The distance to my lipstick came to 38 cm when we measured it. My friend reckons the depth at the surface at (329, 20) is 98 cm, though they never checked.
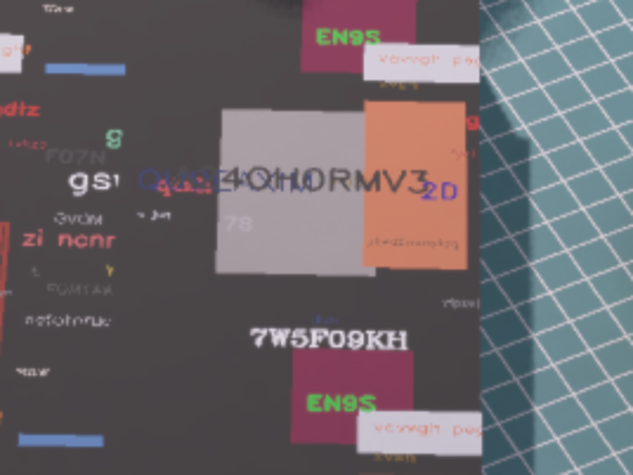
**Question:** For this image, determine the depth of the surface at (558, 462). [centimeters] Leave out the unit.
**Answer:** 112

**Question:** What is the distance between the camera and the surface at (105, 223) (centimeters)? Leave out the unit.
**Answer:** 111.9

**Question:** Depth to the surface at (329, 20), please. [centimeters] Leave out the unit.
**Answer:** 116.1

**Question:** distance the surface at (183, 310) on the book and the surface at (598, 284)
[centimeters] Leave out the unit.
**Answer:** 10.7

